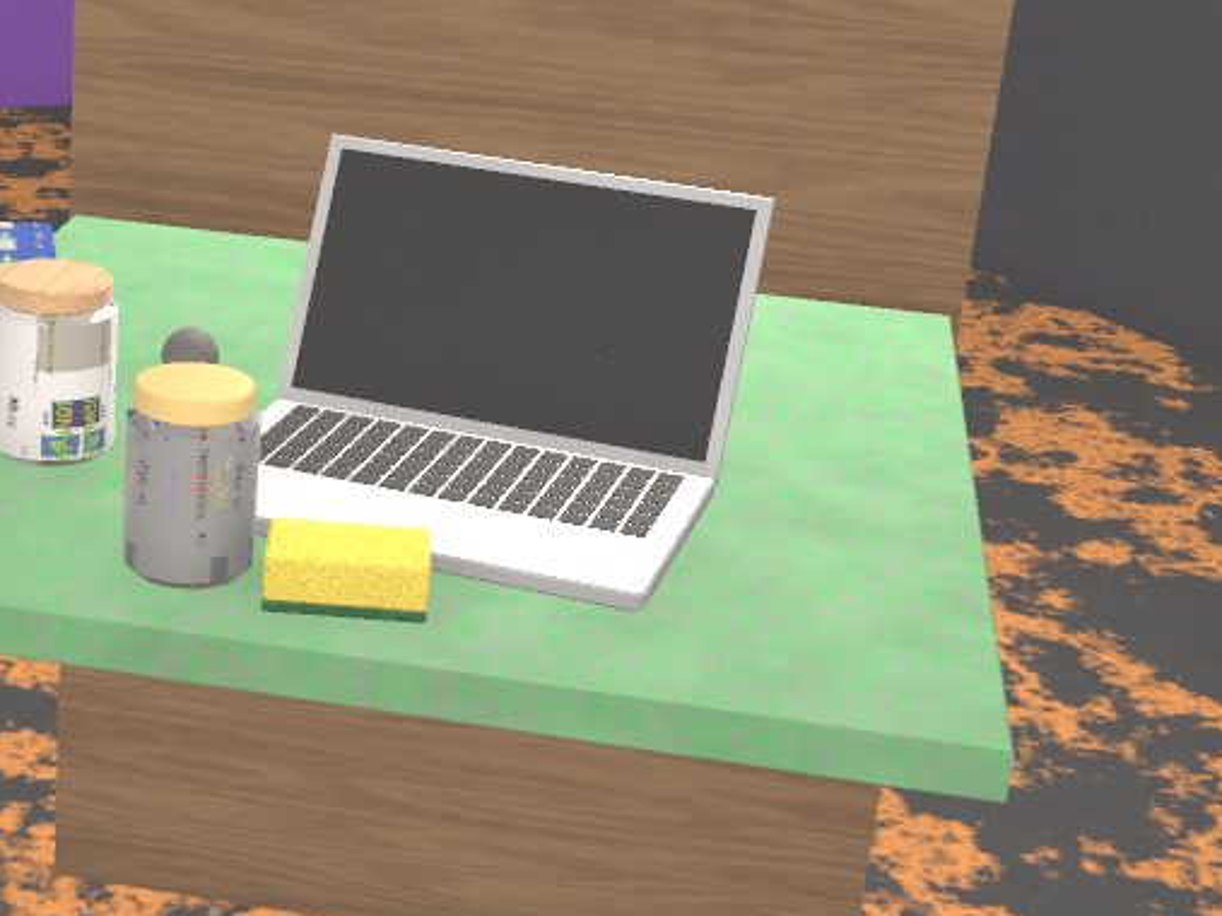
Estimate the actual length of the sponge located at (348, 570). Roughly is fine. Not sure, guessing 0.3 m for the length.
0.1 m
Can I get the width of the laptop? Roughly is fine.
0.3 m
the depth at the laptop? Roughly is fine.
1.6 m
